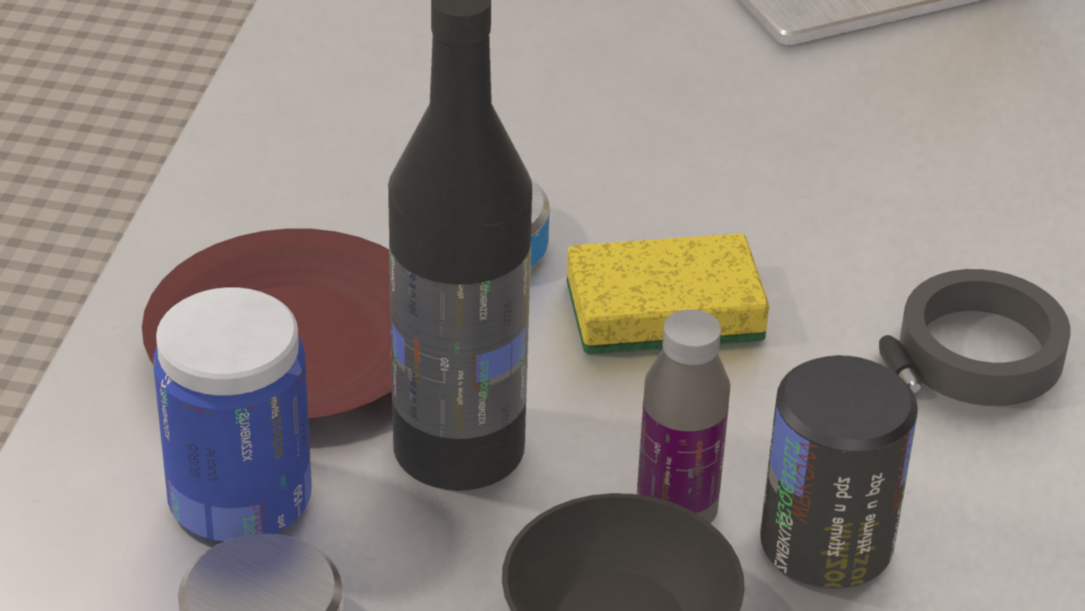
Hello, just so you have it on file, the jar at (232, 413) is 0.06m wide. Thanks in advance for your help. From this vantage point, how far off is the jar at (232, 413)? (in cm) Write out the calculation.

Real size ~ 6.0 cm (from the question)
Opposite edges: (159, 421), (307, 405)
Size in pixels = sqrt((307 - 159)**2 + (421 - 405)**2) = 149 px
Focal length ~ 2380 px
Depth = focal length * real size / size in pixels = 2380 * 6.0 / 149 = 95.8 cm
